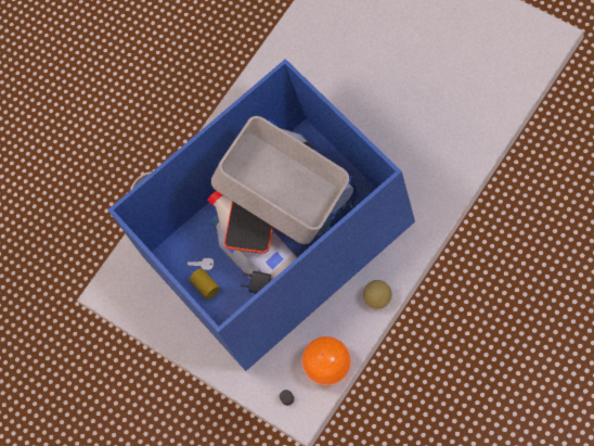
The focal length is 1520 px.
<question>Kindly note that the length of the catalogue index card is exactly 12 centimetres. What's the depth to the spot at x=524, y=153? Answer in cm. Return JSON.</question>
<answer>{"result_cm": 360}</answer>
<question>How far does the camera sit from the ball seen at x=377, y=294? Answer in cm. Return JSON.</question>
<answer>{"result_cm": 261}</answer>
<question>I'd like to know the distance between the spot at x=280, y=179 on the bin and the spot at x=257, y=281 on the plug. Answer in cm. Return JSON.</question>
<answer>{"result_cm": 18}</answer>
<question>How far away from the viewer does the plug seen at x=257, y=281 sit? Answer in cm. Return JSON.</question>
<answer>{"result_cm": 258}</answer>
